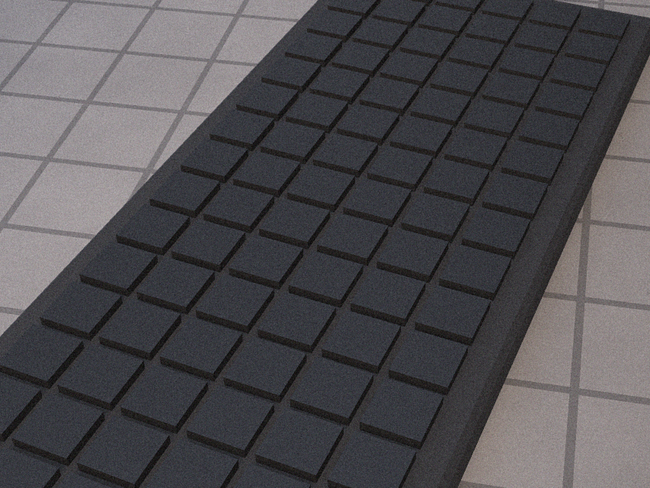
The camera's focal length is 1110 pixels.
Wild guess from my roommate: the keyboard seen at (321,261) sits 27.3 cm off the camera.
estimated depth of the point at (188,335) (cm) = 29.6
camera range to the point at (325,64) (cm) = 40.5
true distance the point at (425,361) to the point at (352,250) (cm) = 4.8
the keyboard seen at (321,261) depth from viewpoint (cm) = 31.8
